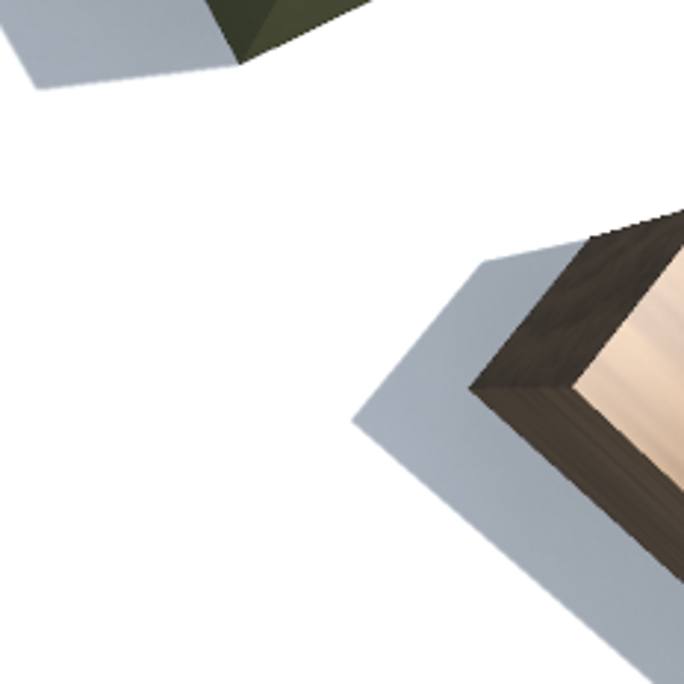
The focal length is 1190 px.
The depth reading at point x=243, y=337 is 16.7 centimetres.
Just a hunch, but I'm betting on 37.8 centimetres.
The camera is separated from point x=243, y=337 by 16.7 centimetres.
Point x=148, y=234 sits 16.5 centimetres from the camera.
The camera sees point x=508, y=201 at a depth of 17.7 centimetres.
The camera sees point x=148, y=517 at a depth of 16.3 centimetres.
